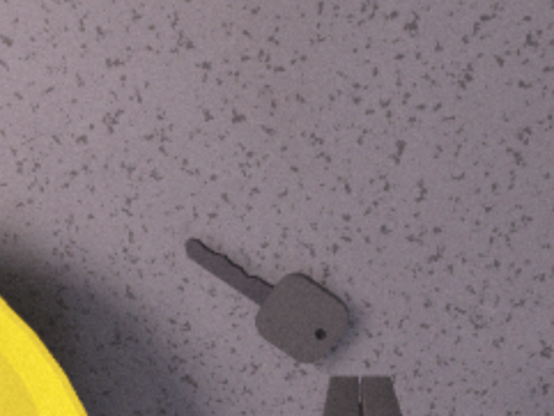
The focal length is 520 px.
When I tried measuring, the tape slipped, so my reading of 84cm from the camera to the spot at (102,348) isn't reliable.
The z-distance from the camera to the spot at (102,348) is 19cm.
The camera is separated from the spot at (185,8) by 16cm.
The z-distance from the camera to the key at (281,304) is 17cm.
